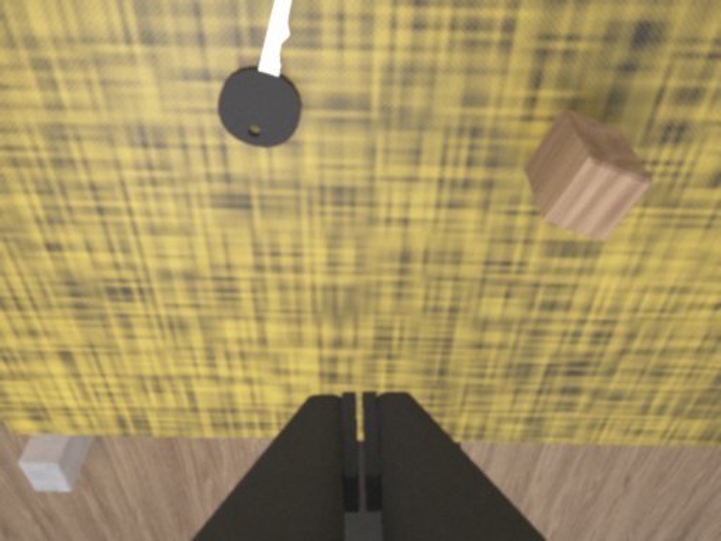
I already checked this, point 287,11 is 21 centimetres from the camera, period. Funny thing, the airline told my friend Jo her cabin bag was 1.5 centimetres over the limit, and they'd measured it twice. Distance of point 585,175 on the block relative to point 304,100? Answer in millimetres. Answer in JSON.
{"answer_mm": 105}

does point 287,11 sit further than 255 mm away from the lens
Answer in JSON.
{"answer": false}

